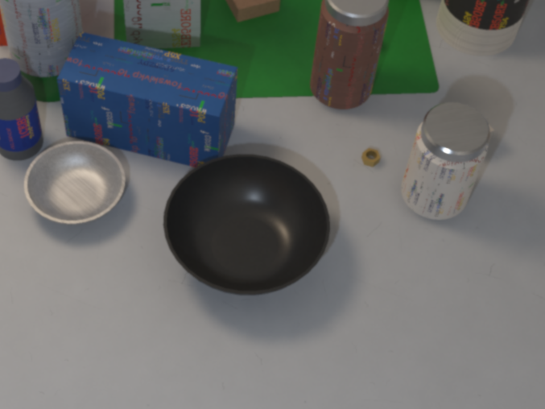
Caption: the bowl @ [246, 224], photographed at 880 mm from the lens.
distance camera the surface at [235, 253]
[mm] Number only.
863
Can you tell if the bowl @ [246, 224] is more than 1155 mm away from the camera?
No.
